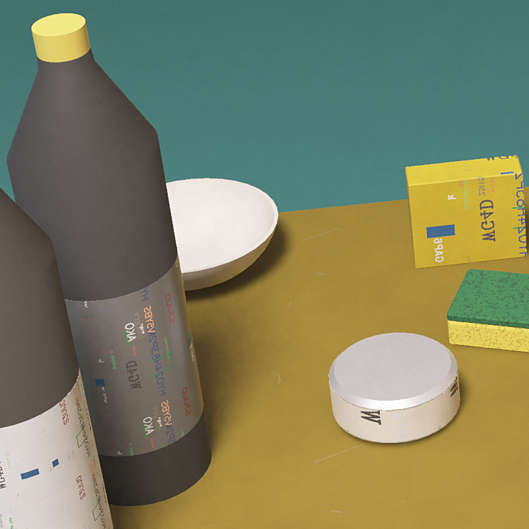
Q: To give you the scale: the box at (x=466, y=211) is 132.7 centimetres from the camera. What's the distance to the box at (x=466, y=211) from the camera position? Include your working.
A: Distance from the camera = 132.7 cm (as stated)
So the depth is 132.7 cm.
